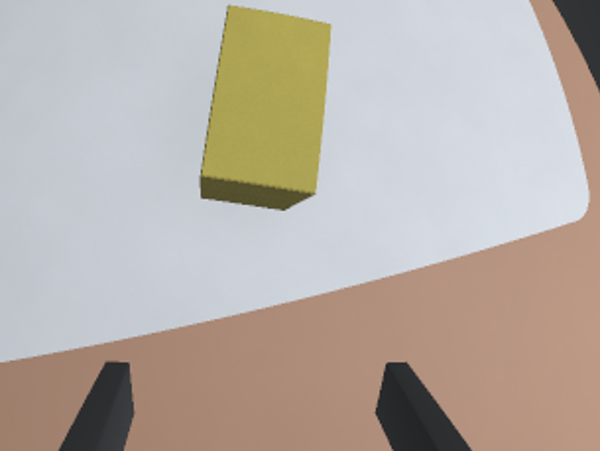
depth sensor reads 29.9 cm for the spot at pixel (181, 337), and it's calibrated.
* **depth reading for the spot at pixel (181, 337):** 29.9 cm
